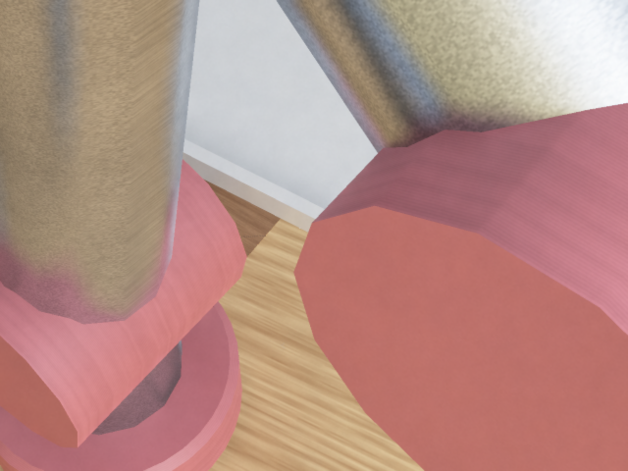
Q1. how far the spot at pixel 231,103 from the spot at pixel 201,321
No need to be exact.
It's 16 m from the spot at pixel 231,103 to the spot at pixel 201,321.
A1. I think there's been a mix-up: it looks like 16 cm, not 16 m.

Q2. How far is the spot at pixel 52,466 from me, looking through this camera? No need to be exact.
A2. 57 cm

